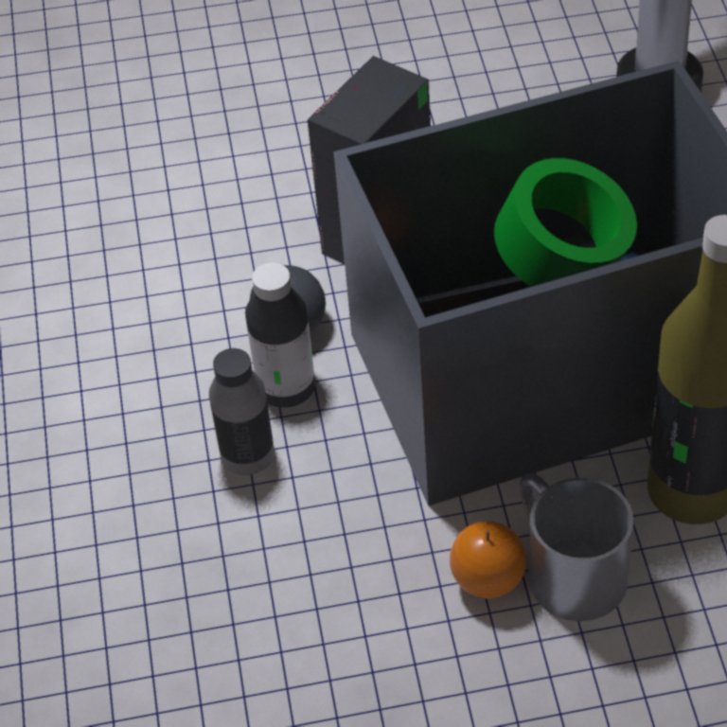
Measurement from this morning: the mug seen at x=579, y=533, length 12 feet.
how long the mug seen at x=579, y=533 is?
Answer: I think there's been a mix-up: it looks like 0.4 feet, not 12 feet.
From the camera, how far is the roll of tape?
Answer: 5 feet
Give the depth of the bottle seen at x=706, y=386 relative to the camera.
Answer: 4.5 feet
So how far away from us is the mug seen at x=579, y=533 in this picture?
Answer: 4.9 feet
